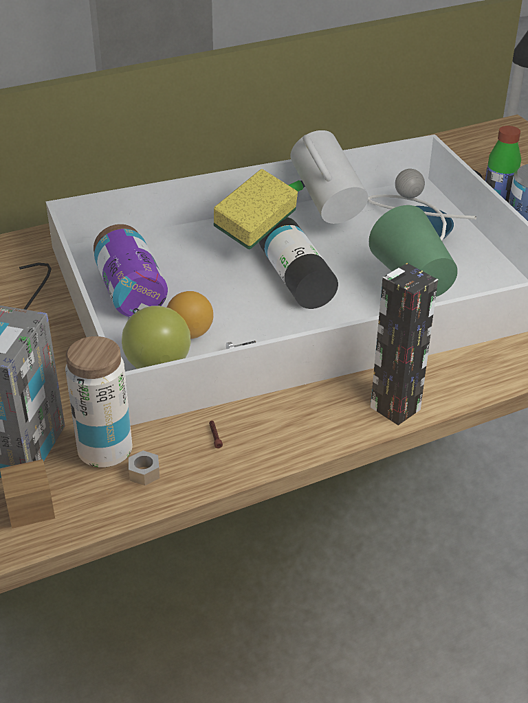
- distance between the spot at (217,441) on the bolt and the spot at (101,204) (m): 0.464
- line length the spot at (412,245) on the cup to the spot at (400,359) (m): 0.194
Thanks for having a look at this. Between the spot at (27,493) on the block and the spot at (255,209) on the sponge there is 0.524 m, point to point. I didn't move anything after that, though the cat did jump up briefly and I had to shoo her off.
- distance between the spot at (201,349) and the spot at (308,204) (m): 0.382
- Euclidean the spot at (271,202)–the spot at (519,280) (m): 0.354
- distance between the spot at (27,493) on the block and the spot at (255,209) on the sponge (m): 0.524
